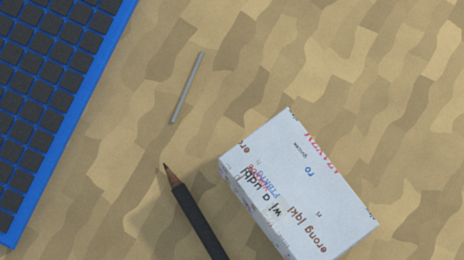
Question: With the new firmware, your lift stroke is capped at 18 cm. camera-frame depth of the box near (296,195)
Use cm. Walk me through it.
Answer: Physical size ≈ 12.0 cm
Opposite edges: (250, 134), (342, 255)
Apparent size = √((342 − 250)² + (255 − 134)²) = 152 px
Focal length ≈ 1100 px
Distance from the camera = focal length × physical size / apparent size = 1100 × 12.0 / 152 = 86.8 cm
